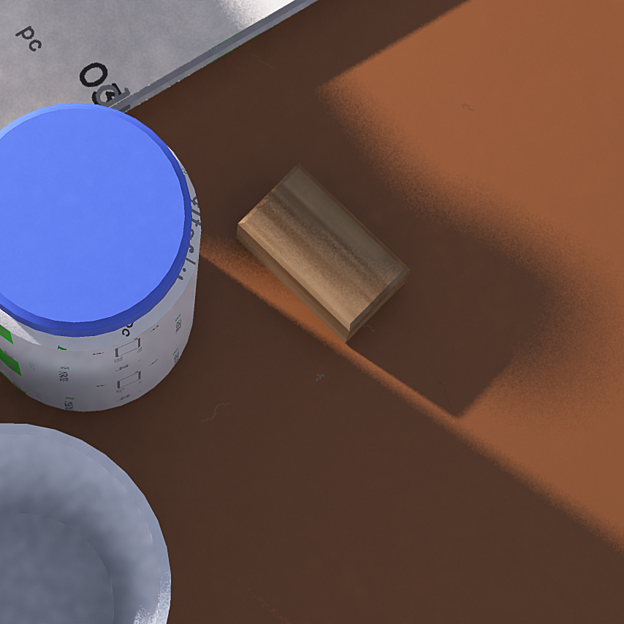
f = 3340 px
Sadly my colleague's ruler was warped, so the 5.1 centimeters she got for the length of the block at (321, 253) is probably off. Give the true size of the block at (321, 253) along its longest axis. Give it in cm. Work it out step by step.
Depth ≈ 101.7 cm
Edges: (264, 197), (379, 308)
Size in pixels = √((379 - 264)² + (308 - 197)²) = 160 px
Actual size = depth × size in pixels / focal length = 101.7 × 160 / 3340 = 4.9 cm
